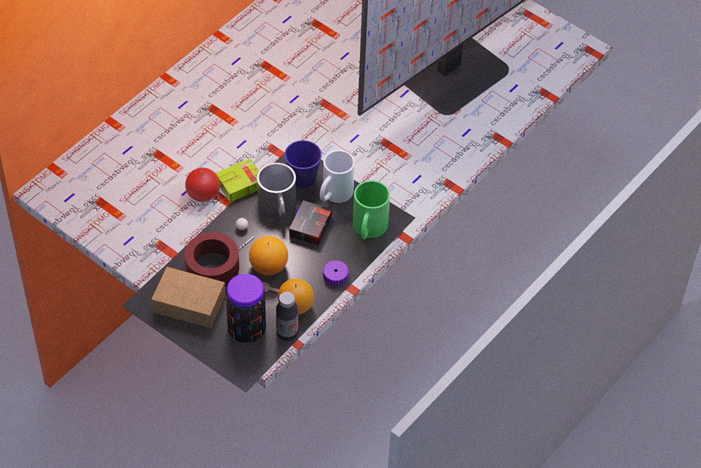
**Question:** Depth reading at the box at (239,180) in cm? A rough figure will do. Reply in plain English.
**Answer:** 373 centimeters, roughly.

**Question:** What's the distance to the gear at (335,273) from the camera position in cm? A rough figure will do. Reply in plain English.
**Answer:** Around 360 centimeters.

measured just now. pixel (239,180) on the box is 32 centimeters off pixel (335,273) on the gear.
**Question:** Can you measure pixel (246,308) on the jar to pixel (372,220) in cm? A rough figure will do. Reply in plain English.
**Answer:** It comes to 38 centimeters.

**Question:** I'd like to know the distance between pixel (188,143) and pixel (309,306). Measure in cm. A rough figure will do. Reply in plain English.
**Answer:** 54 centimeters

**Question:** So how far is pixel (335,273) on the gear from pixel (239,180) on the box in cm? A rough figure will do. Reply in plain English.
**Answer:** It comes to 32 centimeters.

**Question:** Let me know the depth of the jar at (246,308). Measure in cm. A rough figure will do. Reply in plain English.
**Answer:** 341 centimeters.

